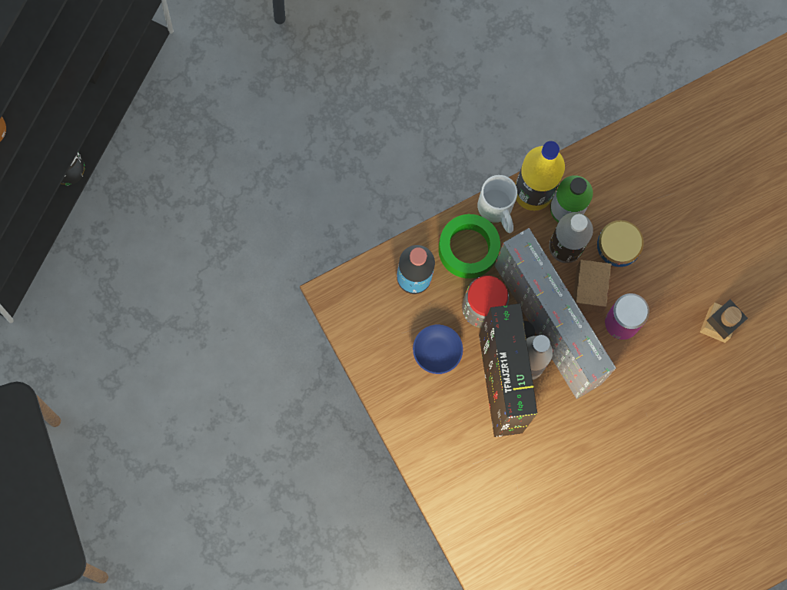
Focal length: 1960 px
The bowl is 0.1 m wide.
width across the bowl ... 0.1 m.
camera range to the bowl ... 3.93 m.
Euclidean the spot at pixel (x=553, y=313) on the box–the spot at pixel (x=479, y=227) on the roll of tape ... 0.3 m.
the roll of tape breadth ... 0.12 m.
